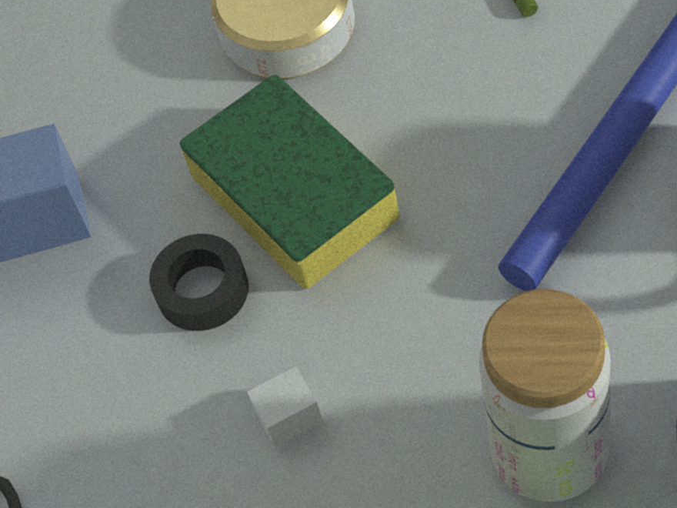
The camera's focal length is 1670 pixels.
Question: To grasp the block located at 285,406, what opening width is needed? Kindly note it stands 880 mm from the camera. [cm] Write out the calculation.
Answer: Distance from the camera = 88.0 cm (as stated)
Endpoints: (259, 420), (311, 392)
Span in the image = √((311 − 259)² + (420 − 392)²) = 59 px
Actual span = distance from the camera × span in the image ÷ focal length = 88.0 × 59 ÷ 1670 = 3.1 cm
